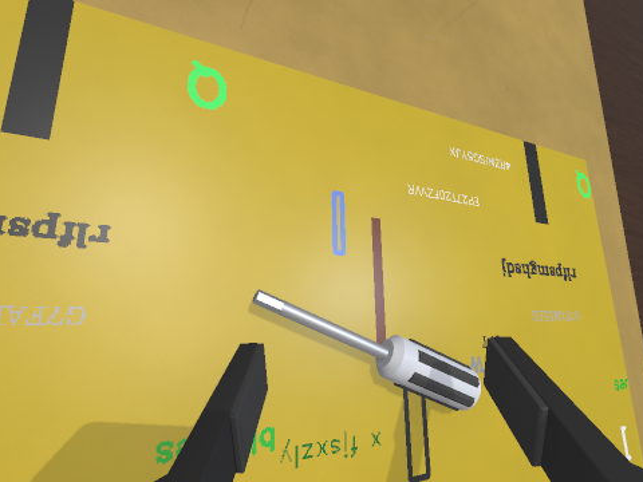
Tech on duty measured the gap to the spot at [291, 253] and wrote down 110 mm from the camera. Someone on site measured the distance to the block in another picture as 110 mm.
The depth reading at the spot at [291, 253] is 110 mm.
